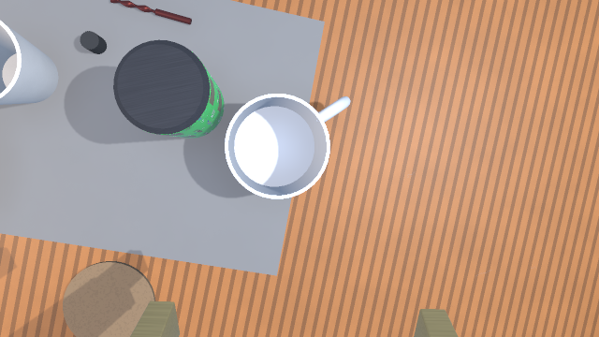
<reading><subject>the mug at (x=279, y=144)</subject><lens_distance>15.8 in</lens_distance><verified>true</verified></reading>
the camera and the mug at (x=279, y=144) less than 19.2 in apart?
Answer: Yes.
